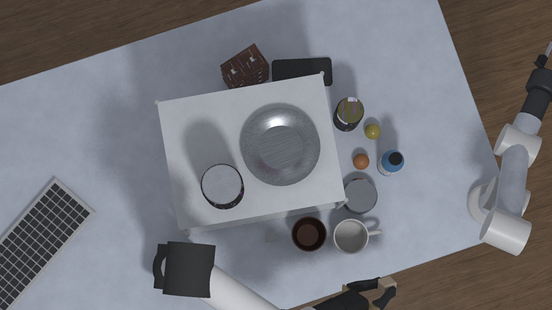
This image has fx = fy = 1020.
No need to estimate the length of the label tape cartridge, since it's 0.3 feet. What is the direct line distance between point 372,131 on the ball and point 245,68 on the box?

1.1 feet

